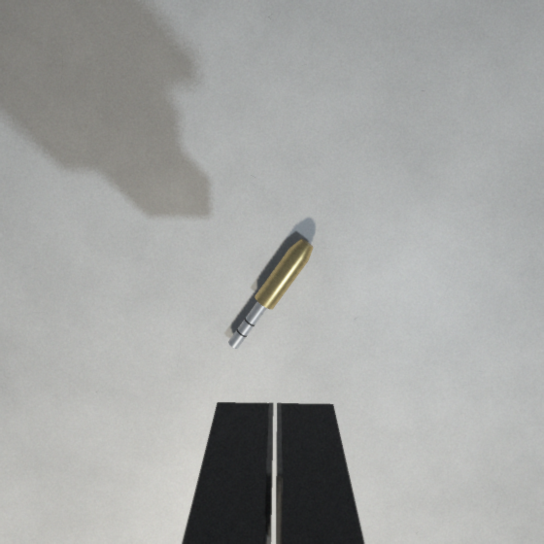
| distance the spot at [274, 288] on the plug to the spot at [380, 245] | 5.8 cm |
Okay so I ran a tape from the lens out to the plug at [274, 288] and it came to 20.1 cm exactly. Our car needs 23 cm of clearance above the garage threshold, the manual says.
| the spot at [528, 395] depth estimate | 22.7 cm |
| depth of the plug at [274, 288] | 20.1 cm |
